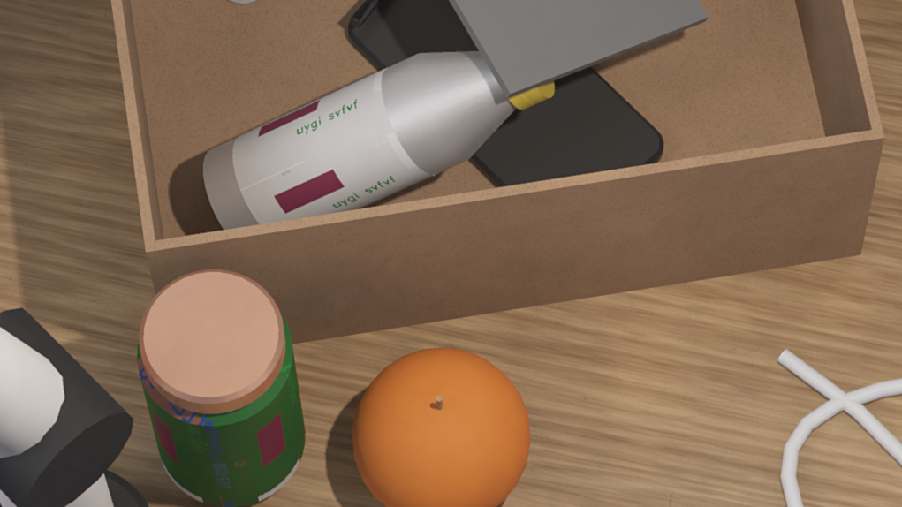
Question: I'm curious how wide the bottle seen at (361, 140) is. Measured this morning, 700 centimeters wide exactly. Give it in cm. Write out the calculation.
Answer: 700 centimeters can't be right, so I'll go by the picture.
Depth ≈ 158.3 cm
Opposite edges: (355, 83), (403, 188)
Apparent size = √((403 - 355)² + (188 - 83)²) = 115 px
Focal length ≈ 3790 px
Physical size = depth · apparent size / focal length = 158.3 · 115 / 3790 = 4.8 cm
